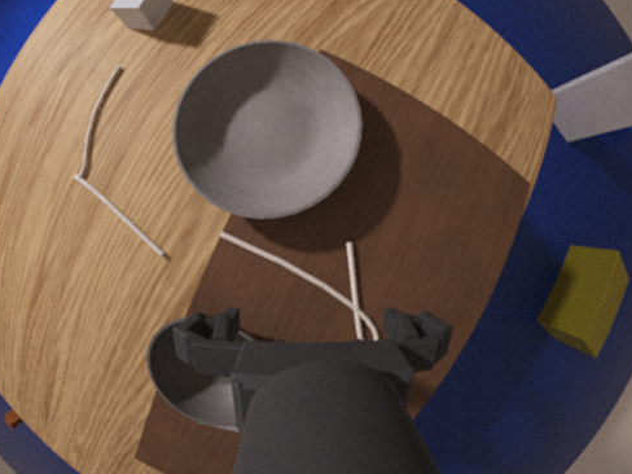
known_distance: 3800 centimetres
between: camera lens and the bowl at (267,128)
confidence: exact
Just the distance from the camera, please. 3800 centimetres can't be right. It looks like about 23.6 centimetres.
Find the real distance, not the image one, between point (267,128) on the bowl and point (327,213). 9.5 centimetres.
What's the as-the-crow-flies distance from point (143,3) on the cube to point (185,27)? 6.1 centimetres.
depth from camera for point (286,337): 25.9 centimetres.
